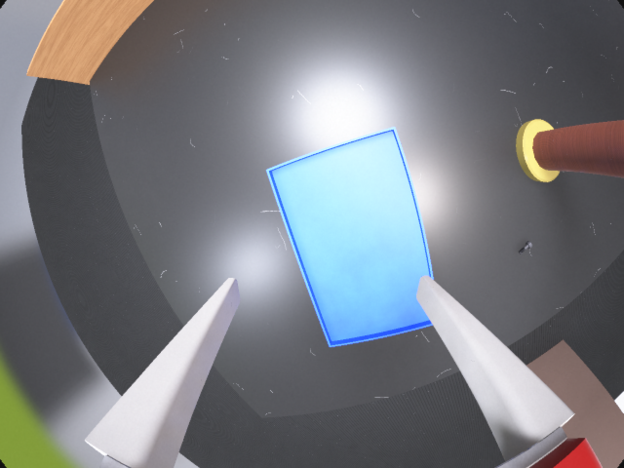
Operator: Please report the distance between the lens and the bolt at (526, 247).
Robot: 25.1cm
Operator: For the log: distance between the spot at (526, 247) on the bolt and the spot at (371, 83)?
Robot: 31.7cm
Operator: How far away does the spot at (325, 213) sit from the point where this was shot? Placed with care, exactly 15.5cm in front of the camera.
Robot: 15.5cm
